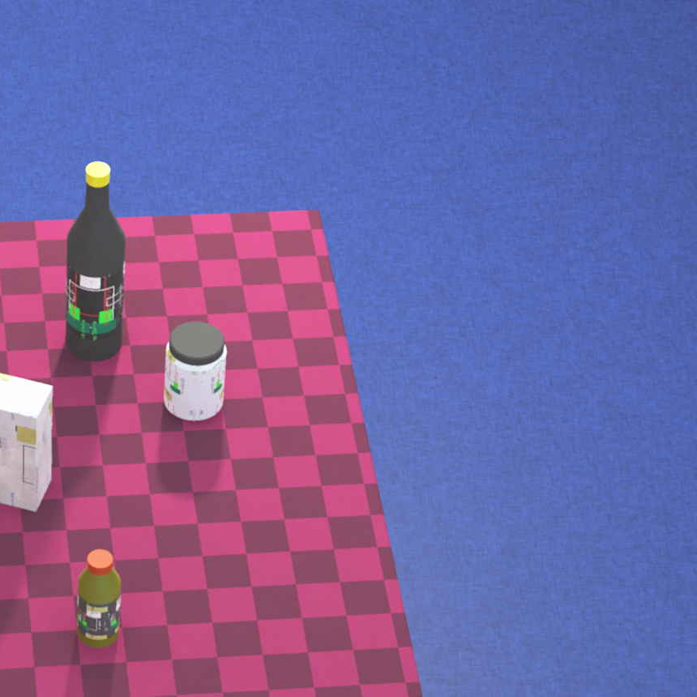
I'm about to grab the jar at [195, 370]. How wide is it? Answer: Around 0.08 m, I'd say.
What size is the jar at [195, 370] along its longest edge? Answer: Approximately 0.13 m.
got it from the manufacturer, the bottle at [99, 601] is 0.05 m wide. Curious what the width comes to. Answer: 0.05 m wide.
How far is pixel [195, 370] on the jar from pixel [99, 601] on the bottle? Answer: I get 0.41 m.
